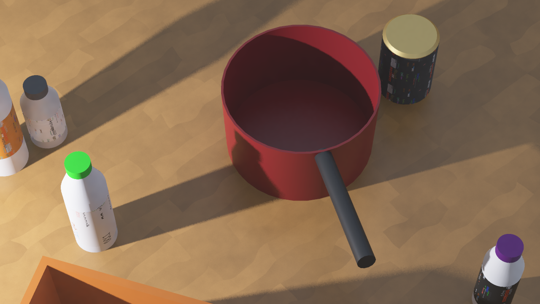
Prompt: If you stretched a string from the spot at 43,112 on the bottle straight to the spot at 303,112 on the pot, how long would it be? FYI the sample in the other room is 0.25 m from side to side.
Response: 0.3 m

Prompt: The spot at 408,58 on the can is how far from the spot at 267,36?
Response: 0.2 m

